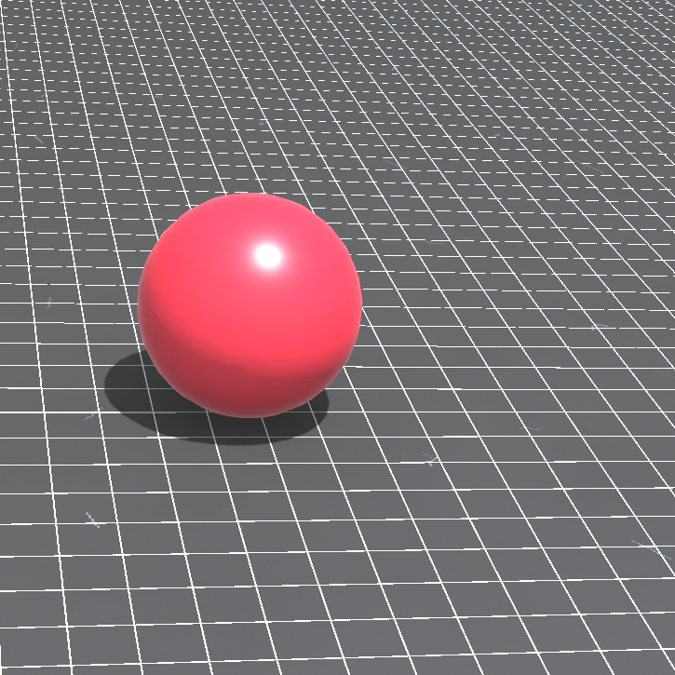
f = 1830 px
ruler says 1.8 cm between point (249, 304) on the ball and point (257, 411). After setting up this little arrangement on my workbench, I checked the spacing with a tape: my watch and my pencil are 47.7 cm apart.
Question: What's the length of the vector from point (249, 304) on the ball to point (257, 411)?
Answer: 1.8 cm, as you mentioned.

